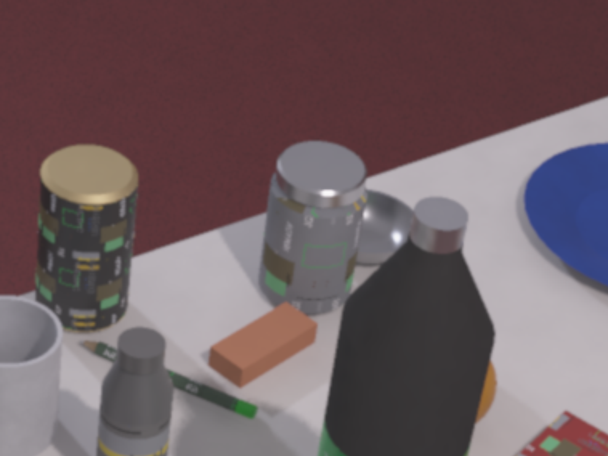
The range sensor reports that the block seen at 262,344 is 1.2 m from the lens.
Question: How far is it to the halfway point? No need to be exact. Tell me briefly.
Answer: It works out to 0.6 m.

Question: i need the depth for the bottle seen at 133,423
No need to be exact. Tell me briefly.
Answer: Depth: 1.1 m.

